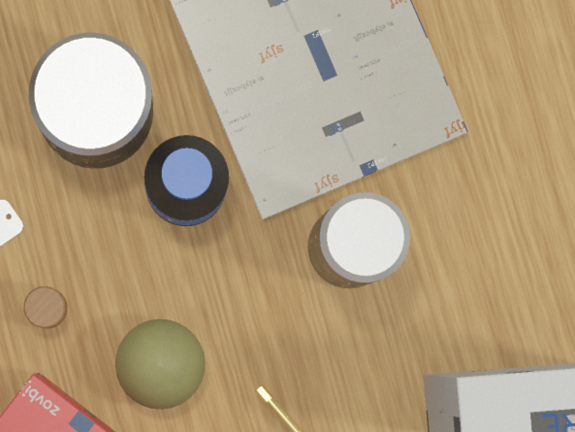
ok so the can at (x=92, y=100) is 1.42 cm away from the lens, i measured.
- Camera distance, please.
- Roughly 1.42 metres. The 1.42 cm figure must have the wrong number or unit.
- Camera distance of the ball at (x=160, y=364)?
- 1.47 metres
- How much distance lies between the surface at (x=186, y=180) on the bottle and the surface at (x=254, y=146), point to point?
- 0.11 metres
